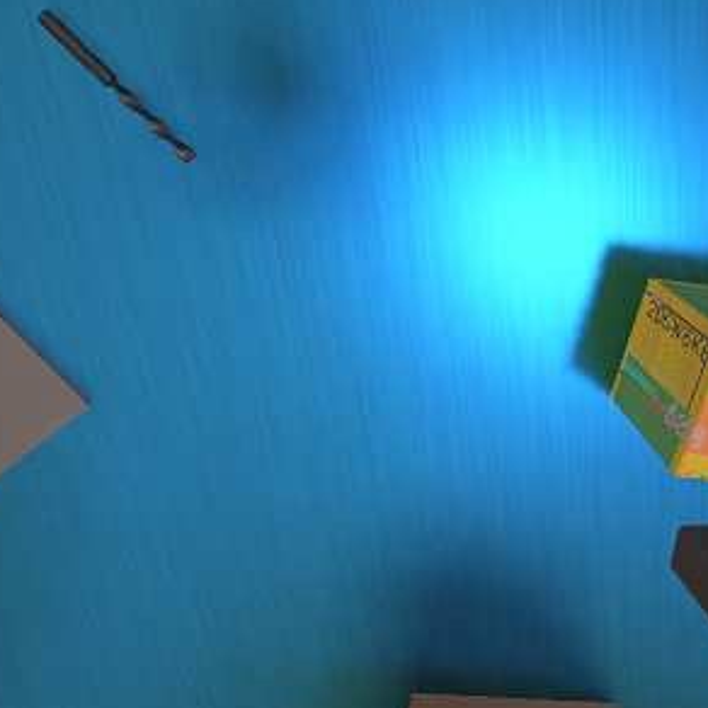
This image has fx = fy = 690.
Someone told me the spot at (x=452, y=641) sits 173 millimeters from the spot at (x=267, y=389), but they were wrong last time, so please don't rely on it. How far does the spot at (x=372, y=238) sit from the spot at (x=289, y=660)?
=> 184 millimeters
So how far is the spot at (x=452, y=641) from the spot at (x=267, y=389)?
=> 137 millimeters
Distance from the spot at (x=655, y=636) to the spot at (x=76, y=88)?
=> 301 millimeters
